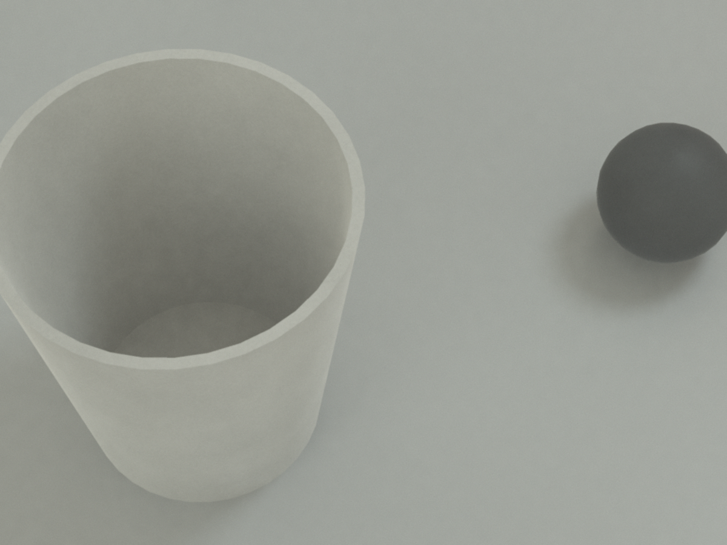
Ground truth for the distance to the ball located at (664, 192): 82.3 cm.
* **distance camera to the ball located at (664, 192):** 82.3 cm
